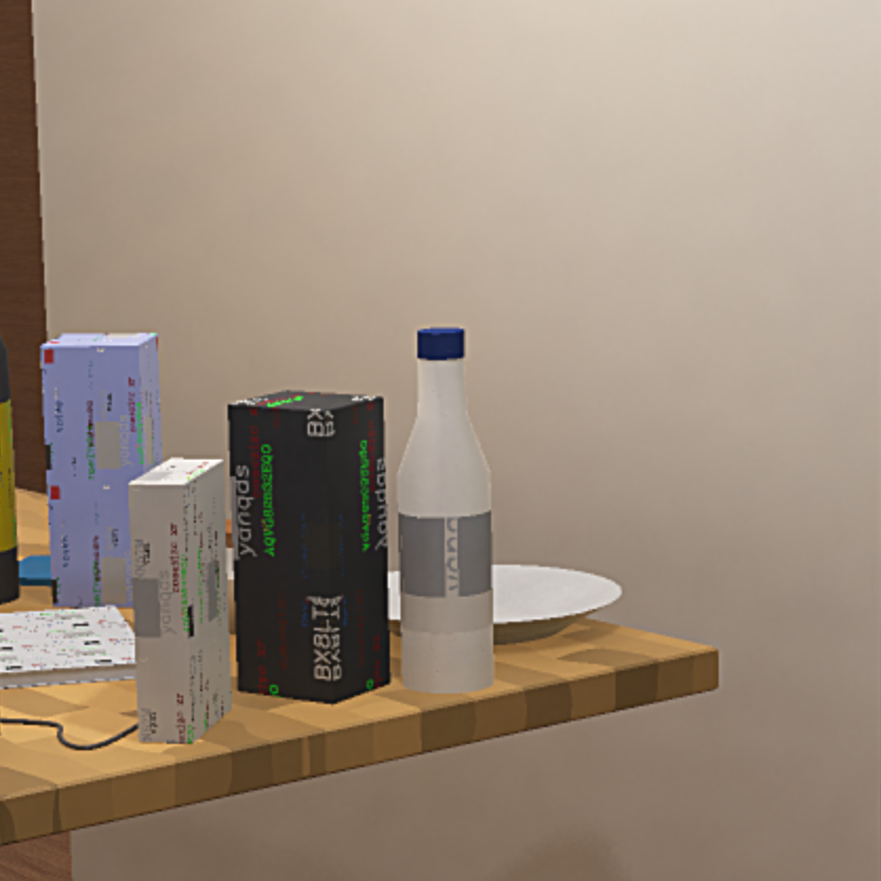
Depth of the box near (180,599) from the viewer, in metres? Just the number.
1.95
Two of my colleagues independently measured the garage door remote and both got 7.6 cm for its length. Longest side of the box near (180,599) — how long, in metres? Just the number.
0.17
